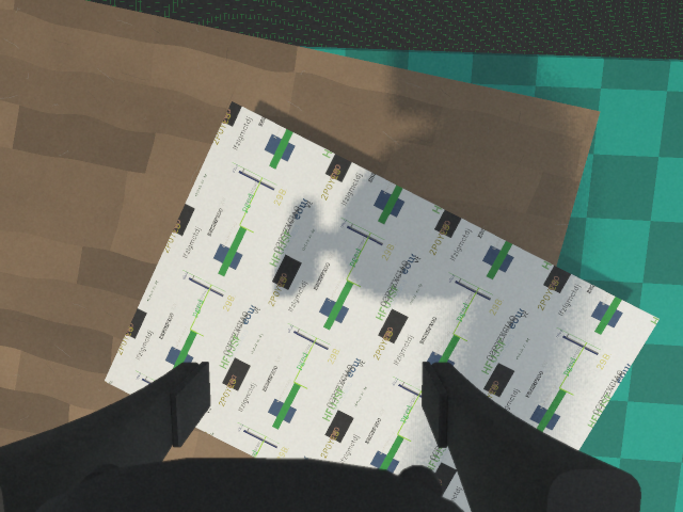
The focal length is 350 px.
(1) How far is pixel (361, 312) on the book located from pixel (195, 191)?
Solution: roughly 9.9 cm
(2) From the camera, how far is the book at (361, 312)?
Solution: Maybe 17.3 cm.
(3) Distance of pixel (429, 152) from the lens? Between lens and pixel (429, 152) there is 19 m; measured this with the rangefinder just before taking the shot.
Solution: That 19 m doesn't fit this picture. I'd estimate 19.4 cm.
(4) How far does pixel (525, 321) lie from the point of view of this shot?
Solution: I'd estimate 17 cm.
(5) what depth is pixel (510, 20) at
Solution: I'd say 78 cm.
